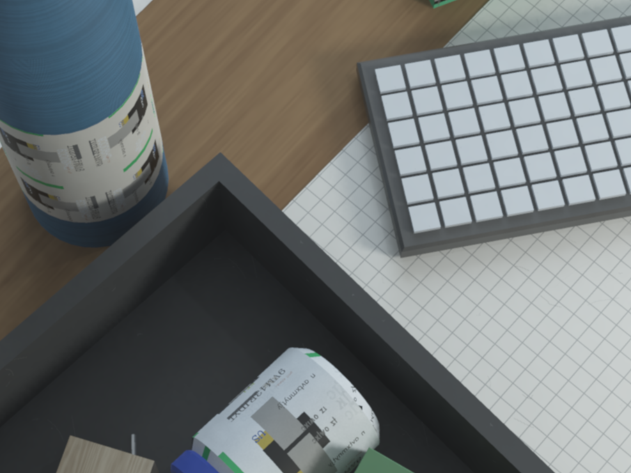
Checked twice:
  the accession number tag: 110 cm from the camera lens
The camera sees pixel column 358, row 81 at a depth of 88.7 cm.
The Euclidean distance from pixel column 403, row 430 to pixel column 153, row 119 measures 22.6 cm.
